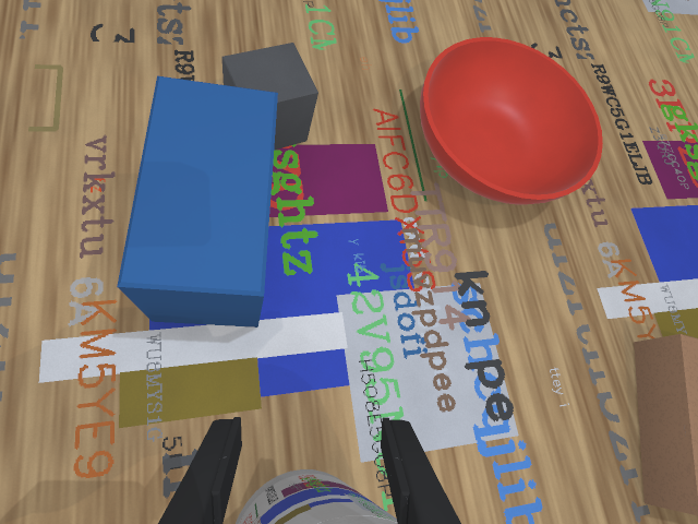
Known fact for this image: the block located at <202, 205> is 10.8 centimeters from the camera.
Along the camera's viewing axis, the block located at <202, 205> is 10.8 centimeters out.
